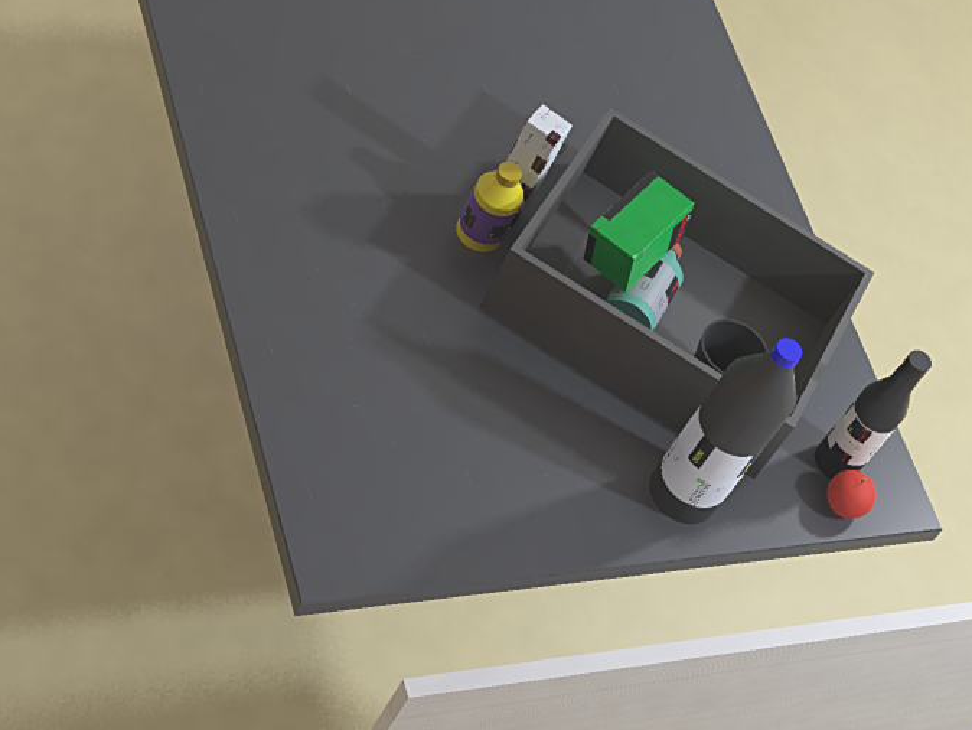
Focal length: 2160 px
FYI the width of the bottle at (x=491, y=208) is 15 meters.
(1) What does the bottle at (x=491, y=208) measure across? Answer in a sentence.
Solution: About 0.06 meters, going by the photo. Is 15 meters a typo?
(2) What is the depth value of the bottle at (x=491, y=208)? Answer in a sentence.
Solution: It's about 2.66 meters away.
